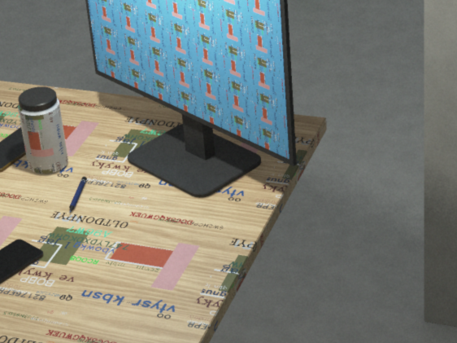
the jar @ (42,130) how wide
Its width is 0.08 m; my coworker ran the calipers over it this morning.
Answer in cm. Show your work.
True size = 8.0 cm (as stated)
So the width is 8.0 cm.
